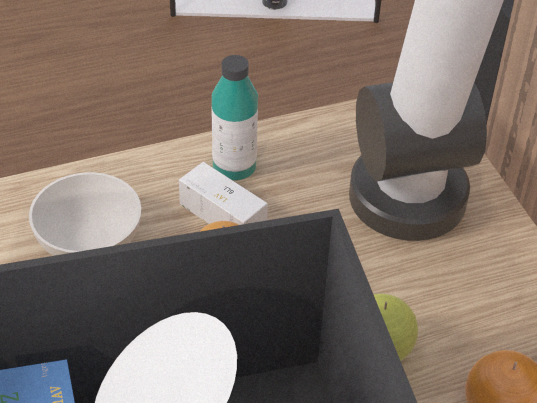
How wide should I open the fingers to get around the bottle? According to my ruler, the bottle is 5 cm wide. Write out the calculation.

Physical size: about 5.0 cm (as stated)
No estimate is needed, so the answer is 5.0 cm.
